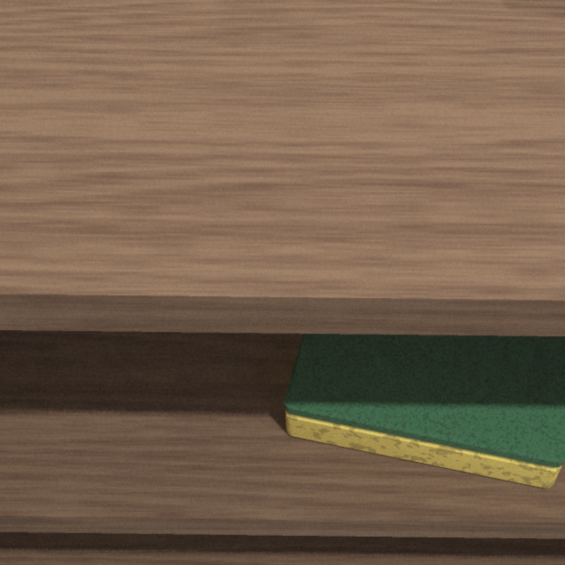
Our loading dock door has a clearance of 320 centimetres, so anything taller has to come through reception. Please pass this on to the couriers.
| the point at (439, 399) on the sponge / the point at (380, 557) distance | 16 centimetres |
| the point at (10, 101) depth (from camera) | 26 centimetres |
